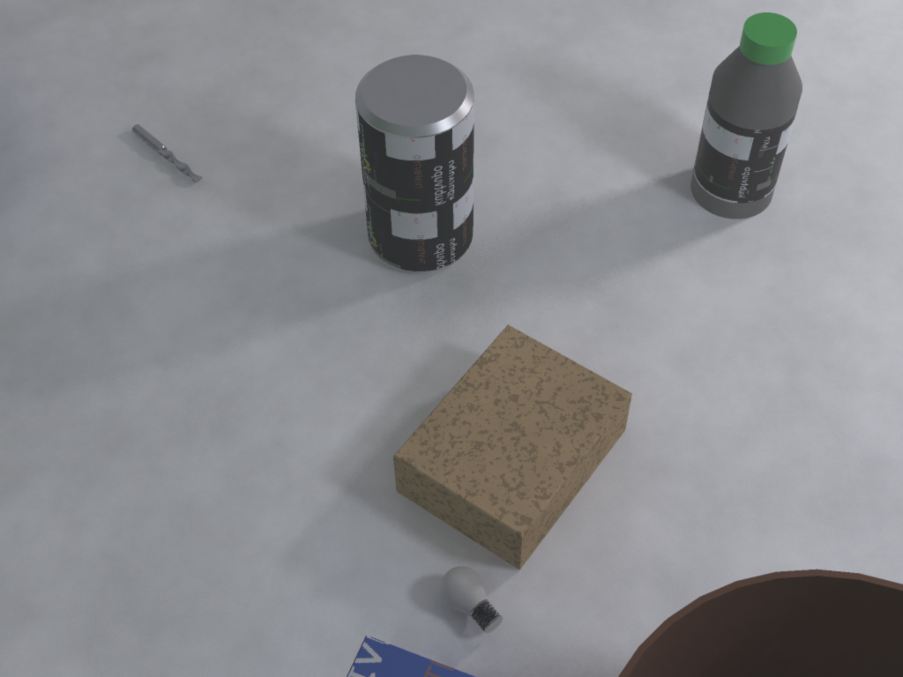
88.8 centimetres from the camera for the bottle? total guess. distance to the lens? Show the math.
True size: about 5.0 cm
Opposite edges: (707, 104), (791, 126)
Size in the image = sqrt((791 - 707)^2 + (126 - 104)^2) = 87 px
Focal length: about 1250 px
Depth = focal length * true size / size in the image = 1250 * 5.0 / 87 = 71.8 cm
